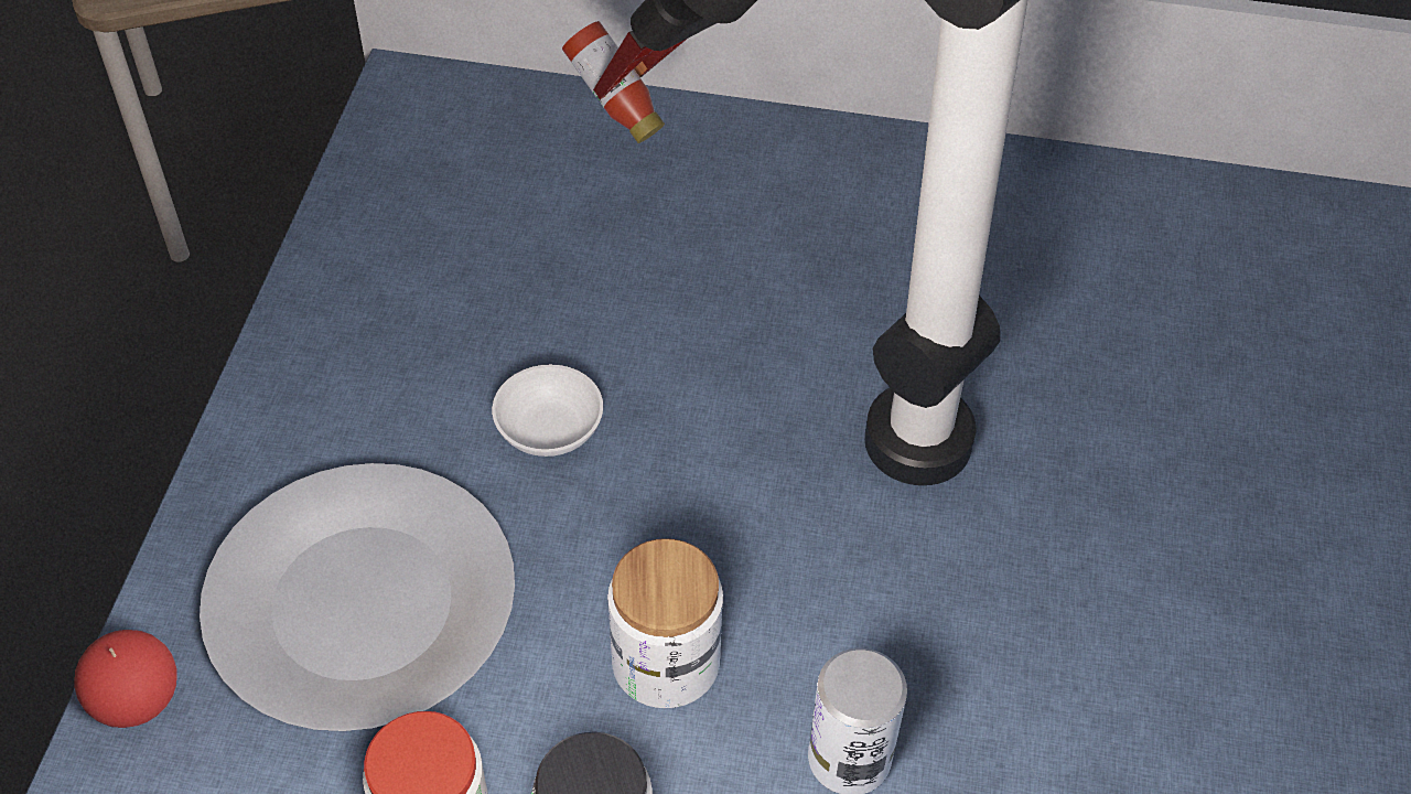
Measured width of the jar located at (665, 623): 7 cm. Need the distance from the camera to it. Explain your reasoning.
Real span ≈ 7.0 cm, as given
Opposite edges: (610, 623), (721, 623)
Span in pixels = 721 - 610 = 111 px
Focal length ≈ 1680 px
Distance = focal length * real span / span in pixels = 1680 * 7.0 / 111 = 105.9 cm
